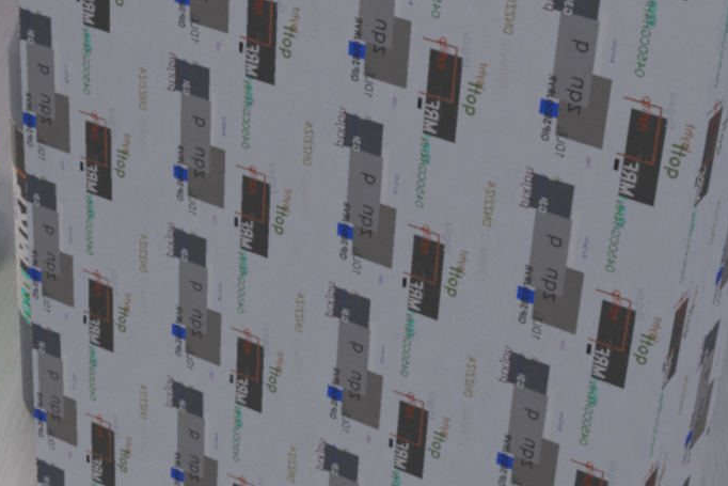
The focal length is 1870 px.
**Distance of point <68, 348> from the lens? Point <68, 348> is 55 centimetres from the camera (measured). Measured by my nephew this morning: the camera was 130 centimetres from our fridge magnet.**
55 centimetres

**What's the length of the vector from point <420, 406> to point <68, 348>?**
11.9 centimetres

